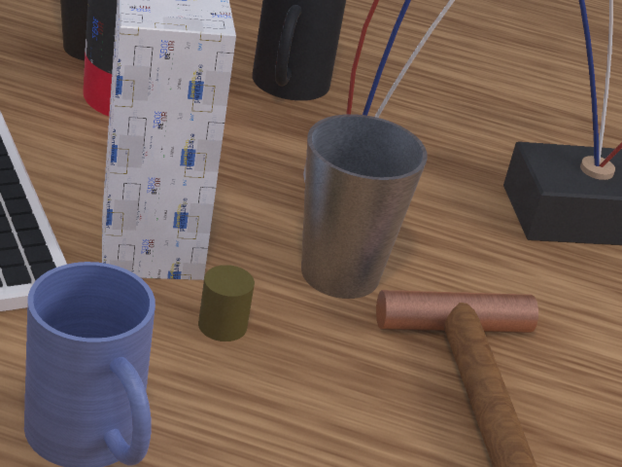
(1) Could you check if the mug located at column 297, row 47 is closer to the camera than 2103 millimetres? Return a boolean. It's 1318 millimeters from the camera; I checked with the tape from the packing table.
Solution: True
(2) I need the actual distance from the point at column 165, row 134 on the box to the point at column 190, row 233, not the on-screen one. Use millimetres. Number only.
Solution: 100
